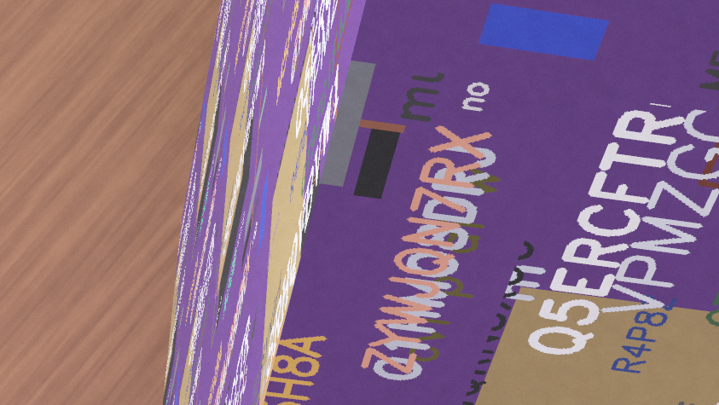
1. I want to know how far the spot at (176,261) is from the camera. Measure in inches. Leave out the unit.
19.5
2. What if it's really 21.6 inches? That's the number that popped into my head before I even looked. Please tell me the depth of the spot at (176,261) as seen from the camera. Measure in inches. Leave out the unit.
19.5
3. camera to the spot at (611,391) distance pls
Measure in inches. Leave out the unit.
8.5
